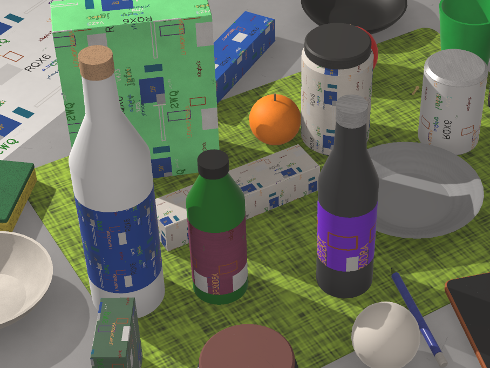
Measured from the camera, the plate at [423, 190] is 50.2 in away.
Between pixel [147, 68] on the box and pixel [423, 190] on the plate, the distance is 13.6 in.
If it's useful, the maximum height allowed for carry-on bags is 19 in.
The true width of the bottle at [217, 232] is 2.2 in.
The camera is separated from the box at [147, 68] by 47 in.
